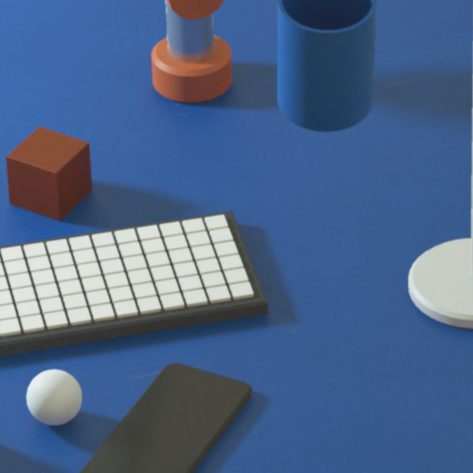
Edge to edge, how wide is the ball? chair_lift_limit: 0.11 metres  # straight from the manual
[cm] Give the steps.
Distance from the camera ≈ 284.5 cm
Edge pixels: (34, 417), (73, 378)
Apparent size = √((73 - 34)² + (417 - 378)²) = 55 px
Focal length ≈ 3690 px
Physical size = distance from the camera · apparent size / focal length = 284.5 · 55 / 3690 = 4.2 cm
